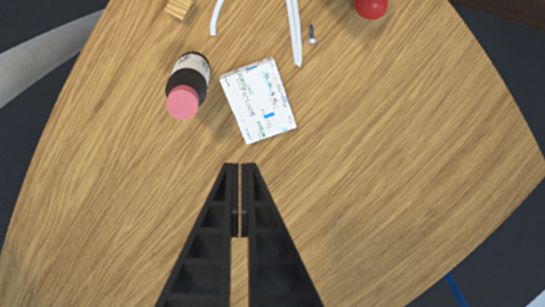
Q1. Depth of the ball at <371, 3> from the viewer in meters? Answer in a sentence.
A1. It's roughly 0.361 m from the lens.

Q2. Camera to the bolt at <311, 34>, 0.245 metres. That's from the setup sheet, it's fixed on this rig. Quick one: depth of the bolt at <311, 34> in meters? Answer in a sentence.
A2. That's 0.245 m.

